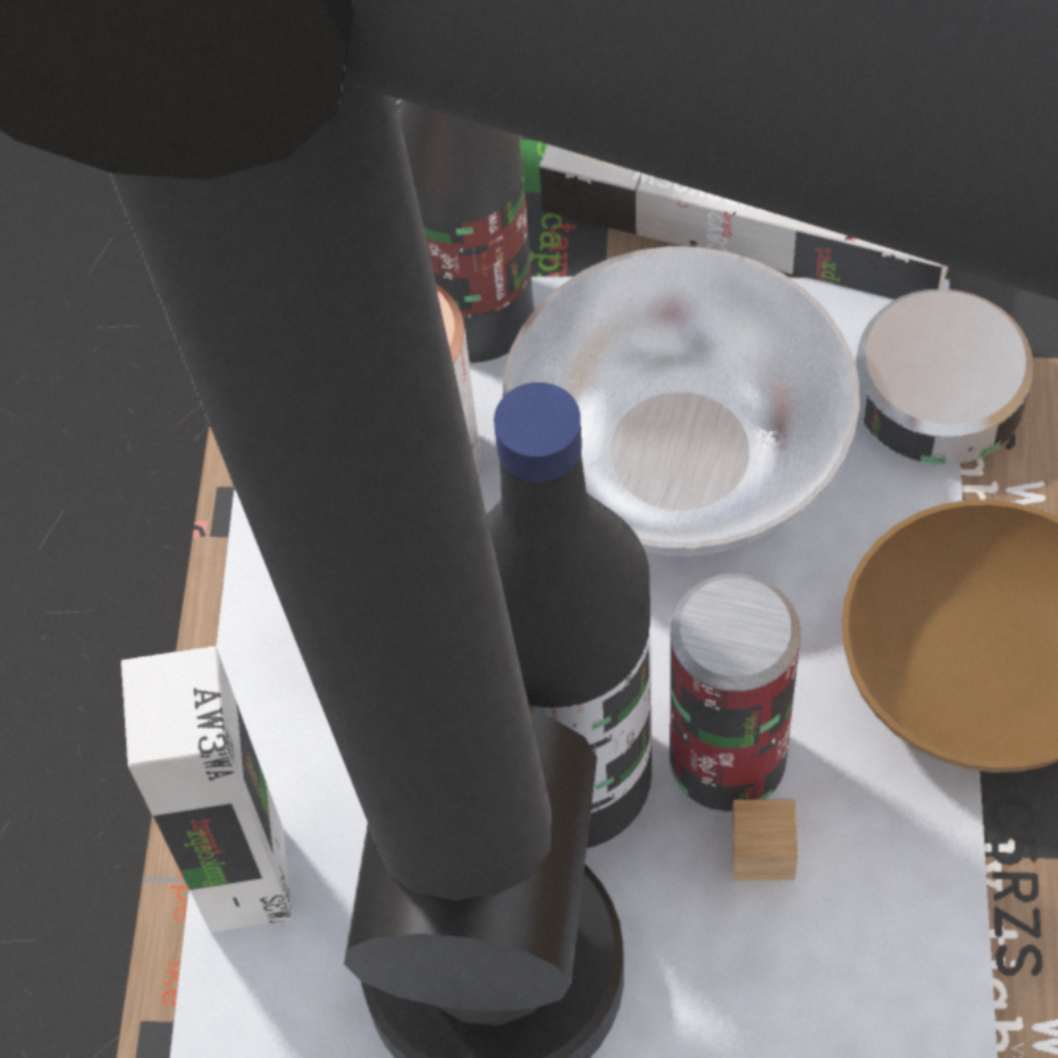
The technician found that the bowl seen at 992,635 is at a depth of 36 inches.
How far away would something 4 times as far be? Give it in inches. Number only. 144
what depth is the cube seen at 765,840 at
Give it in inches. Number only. 33.6
